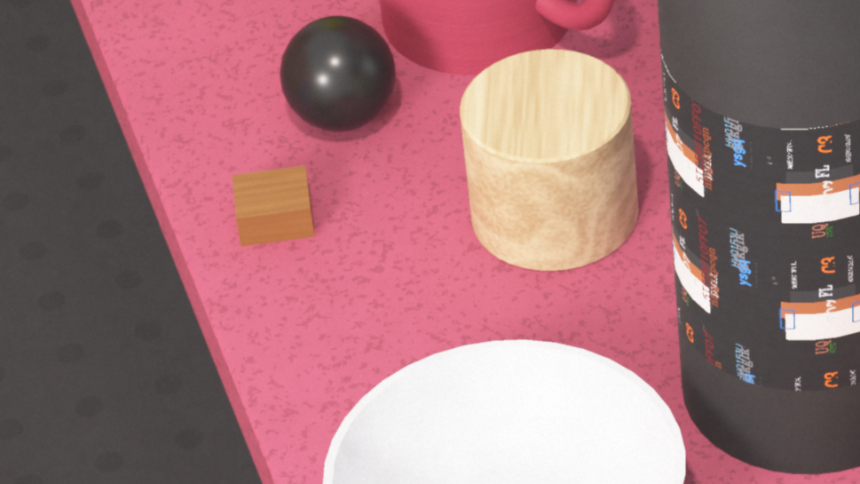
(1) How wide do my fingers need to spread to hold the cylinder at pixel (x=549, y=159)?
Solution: 0.06 m.
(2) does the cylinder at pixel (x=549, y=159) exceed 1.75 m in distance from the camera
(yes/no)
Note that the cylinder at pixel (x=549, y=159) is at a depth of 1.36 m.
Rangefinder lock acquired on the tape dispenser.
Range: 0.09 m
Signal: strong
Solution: No.
